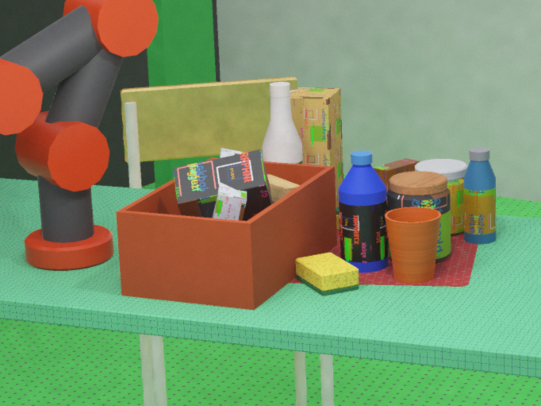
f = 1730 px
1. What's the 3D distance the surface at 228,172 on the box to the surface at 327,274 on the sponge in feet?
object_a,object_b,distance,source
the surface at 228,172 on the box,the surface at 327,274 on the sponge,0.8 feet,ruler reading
0.8 feet.
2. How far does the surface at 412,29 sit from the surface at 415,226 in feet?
15.9 feet.
